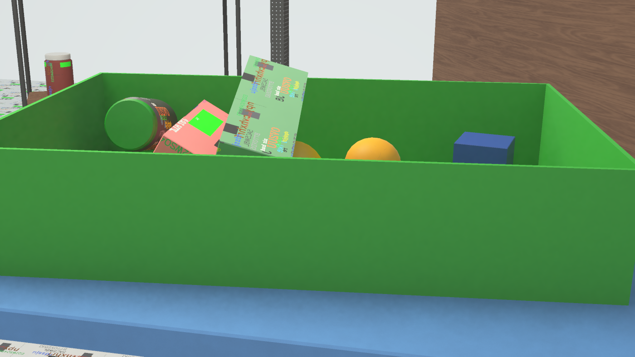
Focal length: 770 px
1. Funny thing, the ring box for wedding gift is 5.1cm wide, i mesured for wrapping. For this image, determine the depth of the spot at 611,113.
Approx. 396.7cm
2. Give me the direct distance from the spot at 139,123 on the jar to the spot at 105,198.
Approx. 26.5cm
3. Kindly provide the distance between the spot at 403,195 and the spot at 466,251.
Approx. 7.3cm
